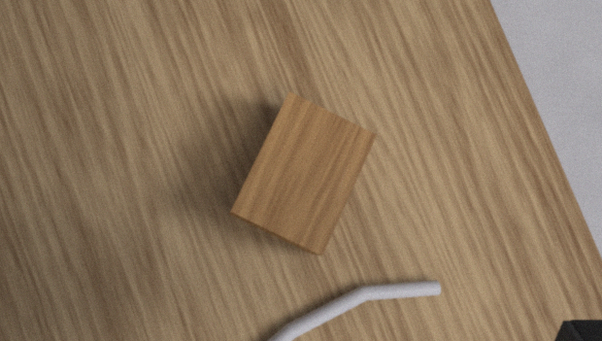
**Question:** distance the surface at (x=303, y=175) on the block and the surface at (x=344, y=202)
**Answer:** 1.5 centimetres

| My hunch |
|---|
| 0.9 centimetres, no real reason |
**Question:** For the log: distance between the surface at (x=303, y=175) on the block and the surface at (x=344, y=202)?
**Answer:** 1.5 centimetres

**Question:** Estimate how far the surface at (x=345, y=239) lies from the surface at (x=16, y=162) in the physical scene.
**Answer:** 11.2 centimetres

